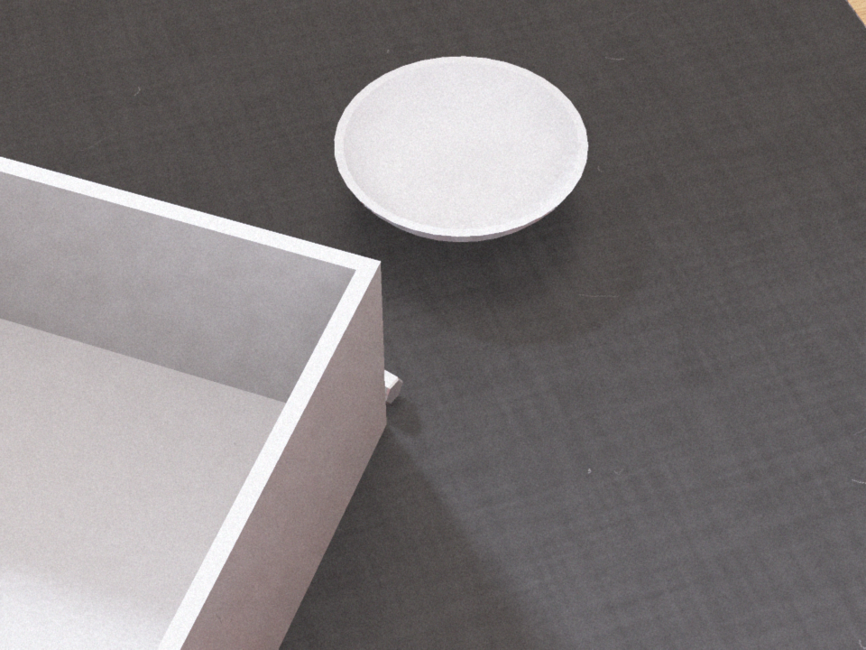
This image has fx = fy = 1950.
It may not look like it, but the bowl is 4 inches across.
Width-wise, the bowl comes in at 4 inches.
